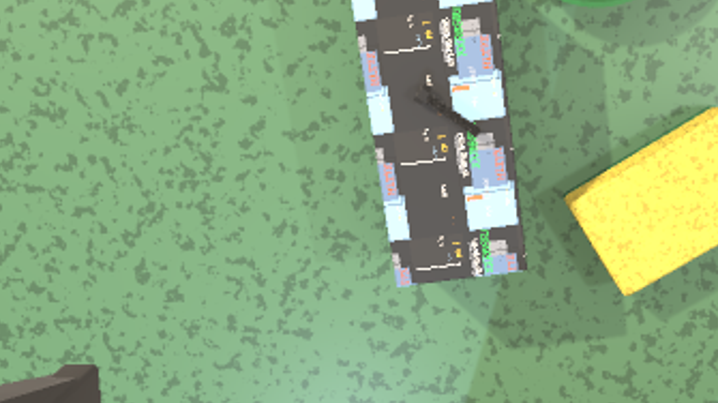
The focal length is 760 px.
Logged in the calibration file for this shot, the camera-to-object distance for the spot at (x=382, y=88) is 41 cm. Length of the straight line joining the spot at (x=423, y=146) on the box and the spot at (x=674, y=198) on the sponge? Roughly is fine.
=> 16 cm
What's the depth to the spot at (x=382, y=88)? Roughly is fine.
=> 41 cm from the camera.
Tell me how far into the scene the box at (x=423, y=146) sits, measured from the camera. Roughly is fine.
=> The depth is 41 cm.
